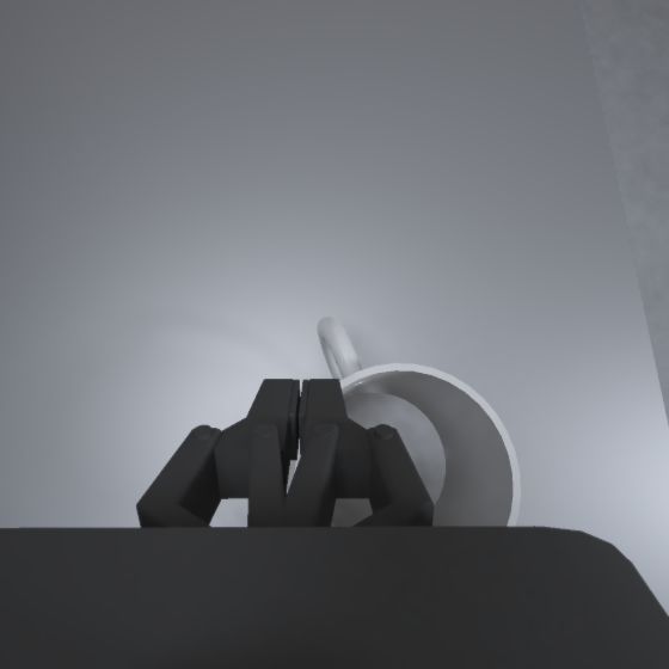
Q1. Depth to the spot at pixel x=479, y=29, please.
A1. roughly 35.8 cm

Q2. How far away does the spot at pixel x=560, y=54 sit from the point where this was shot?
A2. roughly 35.5 cm

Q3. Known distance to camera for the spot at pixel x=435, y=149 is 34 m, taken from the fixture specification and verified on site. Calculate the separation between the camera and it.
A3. About 33.6 cm, going by the photo. Is 34 m a typo?

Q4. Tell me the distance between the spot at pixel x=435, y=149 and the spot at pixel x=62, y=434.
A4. roughly 31.1 cm

